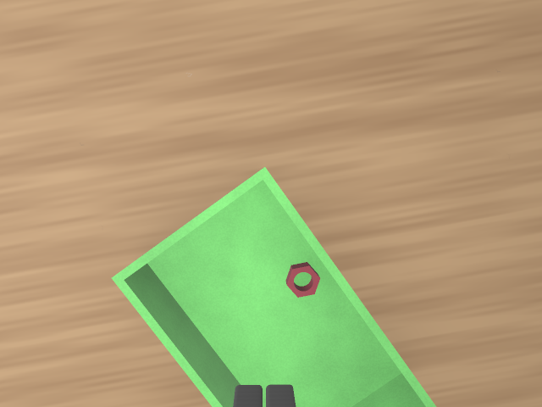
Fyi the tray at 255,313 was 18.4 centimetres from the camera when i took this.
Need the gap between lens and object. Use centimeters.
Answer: The depth is 18.4 centimetres.
